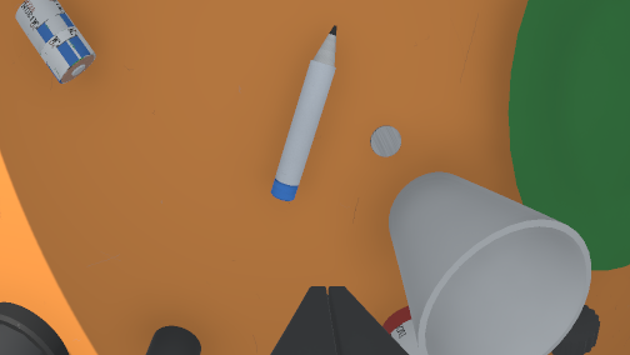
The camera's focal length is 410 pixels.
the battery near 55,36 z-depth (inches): 6.9
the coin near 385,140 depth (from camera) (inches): 9.1
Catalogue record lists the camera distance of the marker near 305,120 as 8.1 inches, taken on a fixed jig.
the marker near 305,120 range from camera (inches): 8.1
